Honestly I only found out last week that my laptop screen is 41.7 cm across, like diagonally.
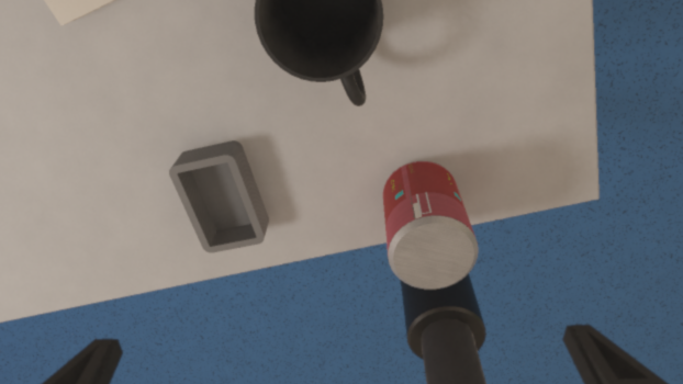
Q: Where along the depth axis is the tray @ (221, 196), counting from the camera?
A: About 52.3 cm from the camera.
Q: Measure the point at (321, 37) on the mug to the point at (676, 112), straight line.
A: It comes to 115.4 cm.
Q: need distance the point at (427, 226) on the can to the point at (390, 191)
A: That's roughly 8.2 cm.
